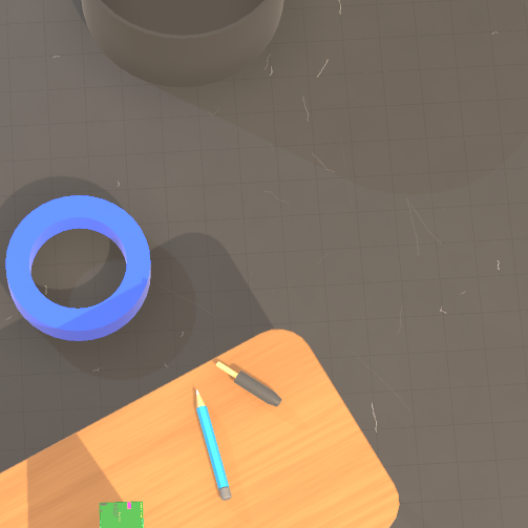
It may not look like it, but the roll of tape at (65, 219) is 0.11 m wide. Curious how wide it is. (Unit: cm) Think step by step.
Real size = 11.0 cm, as given
There's nothing to calculate: the width is 11.0 cm.
